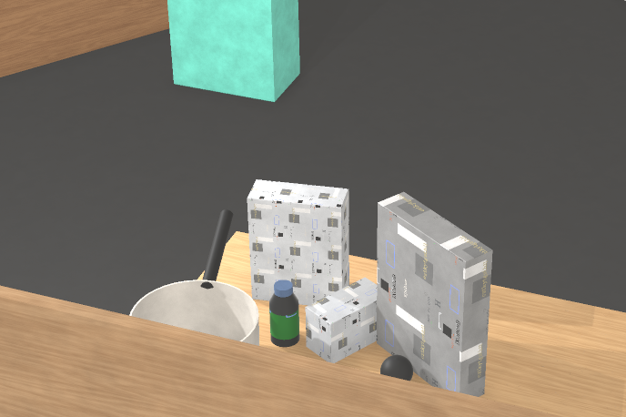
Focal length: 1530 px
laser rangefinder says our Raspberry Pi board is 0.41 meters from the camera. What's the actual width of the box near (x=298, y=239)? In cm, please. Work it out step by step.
Depth ≈ 251.4 cm
Edge pixels: (249, 242), (348, 242)
Size in the image = 348 - 249 = 99 px
True size = depth × size in the image / focal length = 251.4 × 99 / 1530 = 16.3 cm
